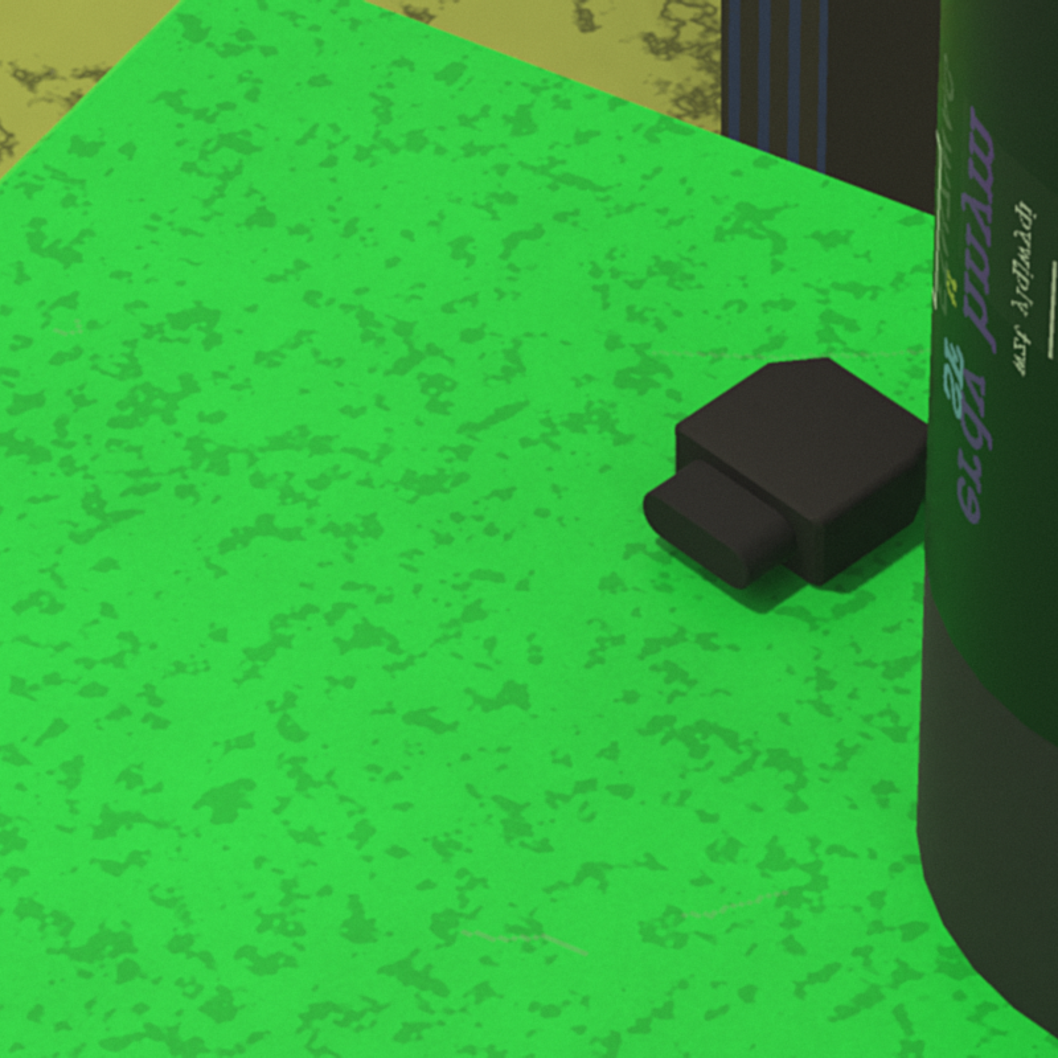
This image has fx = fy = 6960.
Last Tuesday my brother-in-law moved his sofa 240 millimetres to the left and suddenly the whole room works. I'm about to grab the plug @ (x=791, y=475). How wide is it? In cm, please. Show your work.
Depth ≈ 74.1 cm
Edge pixels: (693, 412), (882, 541)
Apparent size = √((882 − 693)² + (541 − 412)²) = 229 px
Real size = depth × apparent size ÷ focal length = 74.1 × 229 ÷ 6960 = 2.4 cm
